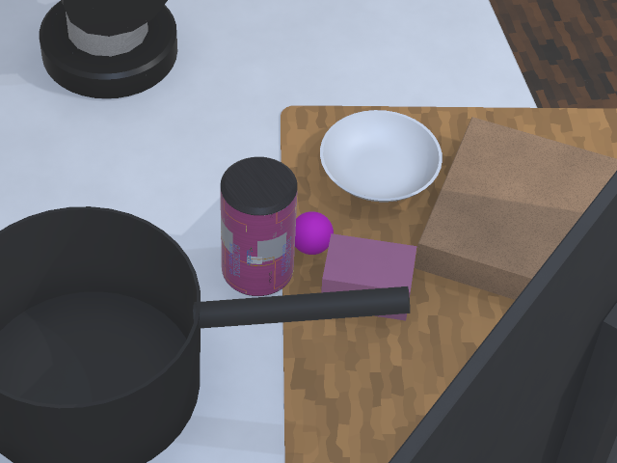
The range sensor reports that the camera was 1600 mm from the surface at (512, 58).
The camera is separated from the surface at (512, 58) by 1600 mm.
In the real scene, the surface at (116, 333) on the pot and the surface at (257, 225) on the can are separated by 175 mm, point to point.
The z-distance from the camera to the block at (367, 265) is 1345 mm.
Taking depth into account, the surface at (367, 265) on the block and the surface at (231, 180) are 156 mm apart.
